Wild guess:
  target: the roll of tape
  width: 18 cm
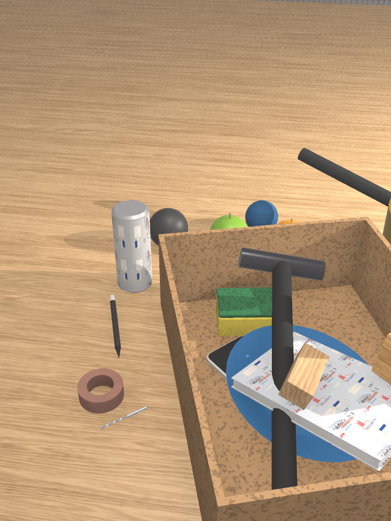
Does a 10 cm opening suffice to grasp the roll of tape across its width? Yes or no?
Yes.

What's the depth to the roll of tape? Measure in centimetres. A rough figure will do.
Around 66 cm.

